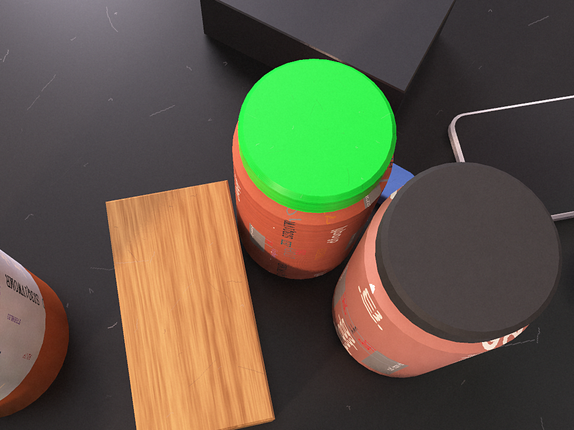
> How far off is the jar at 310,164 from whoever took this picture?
240 mm
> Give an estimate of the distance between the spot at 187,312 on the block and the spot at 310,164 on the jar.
93 mm
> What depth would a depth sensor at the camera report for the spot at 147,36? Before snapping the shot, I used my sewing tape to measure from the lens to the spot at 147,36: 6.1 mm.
Roughly 391 mm. The 6.1 mm figure must have the wrong number or unit.
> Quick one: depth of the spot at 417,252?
221 mm
